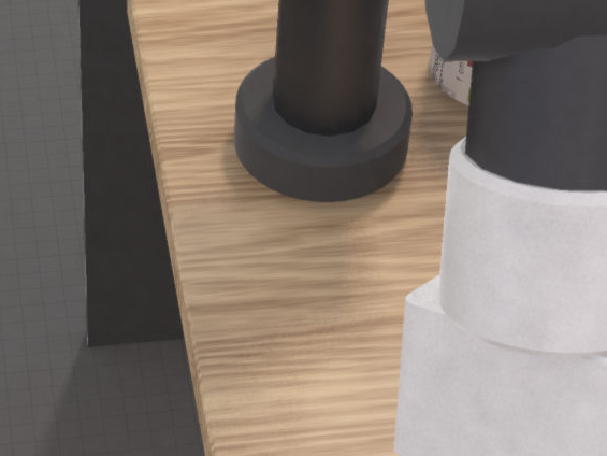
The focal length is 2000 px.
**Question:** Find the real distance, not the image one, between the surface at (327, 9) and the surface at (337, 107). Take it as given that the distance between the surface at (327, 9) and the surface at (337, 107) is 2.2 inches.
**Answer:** 2.2 inches

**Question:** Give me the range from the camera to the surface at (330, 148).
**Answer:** around 35.5 inches

